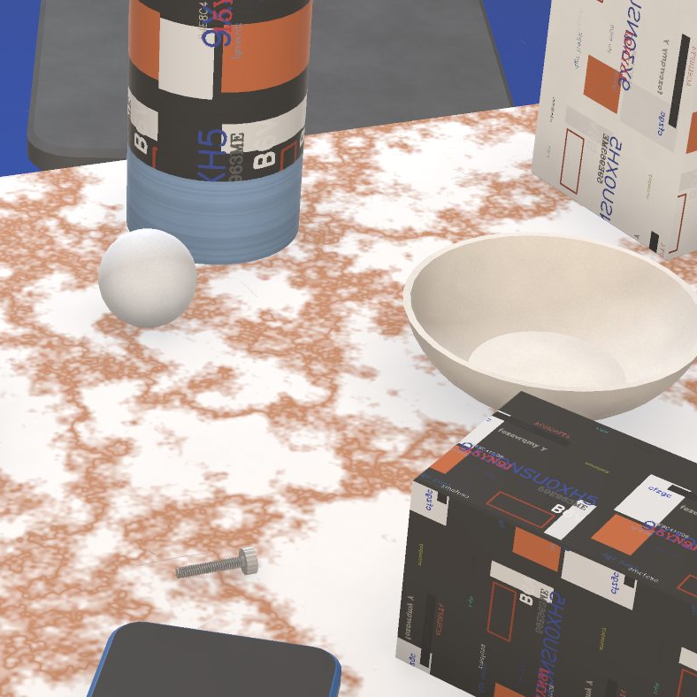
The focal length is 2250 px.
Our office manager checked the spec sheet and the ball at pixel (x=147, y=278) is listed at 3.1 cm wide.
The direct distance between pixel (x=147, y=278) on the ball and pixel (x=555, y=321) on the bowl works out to 13.4 cm.
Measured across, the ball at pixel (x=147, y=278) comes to 3.1 cm.
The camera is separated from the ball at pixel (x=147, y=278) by 70.5 cm.
